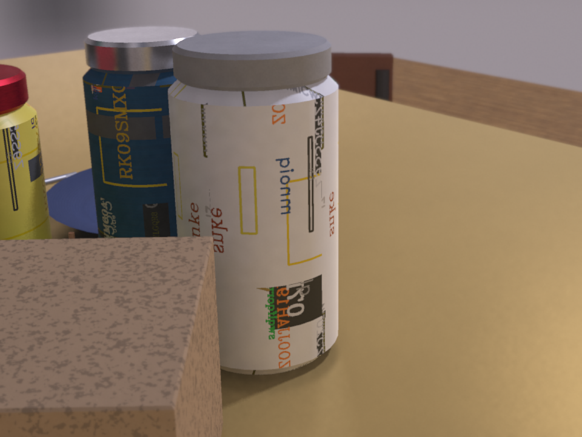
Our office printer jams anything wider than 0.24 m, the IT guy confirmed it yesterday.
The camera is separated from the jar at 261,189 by 0.363 m.
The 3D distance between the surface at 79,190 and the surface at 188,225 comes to 0.256 m.
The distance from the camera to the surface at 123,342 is 0.255 m.
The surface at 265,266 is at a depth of 0.375 m.
